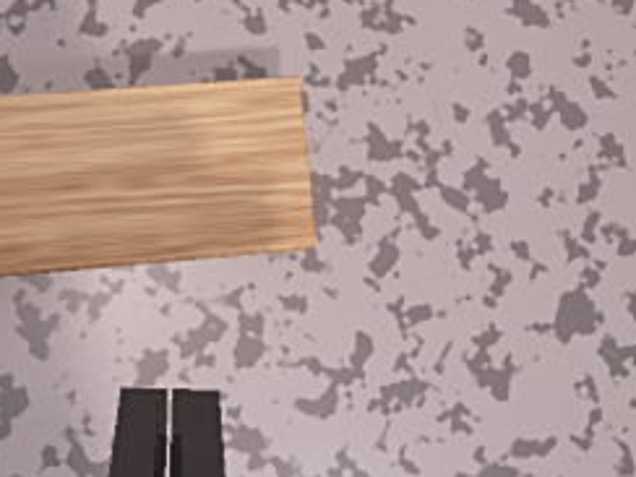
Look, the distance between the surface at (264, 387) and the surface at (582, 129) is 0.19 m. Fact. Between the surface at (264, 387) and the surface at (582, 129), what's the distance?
0.19 m
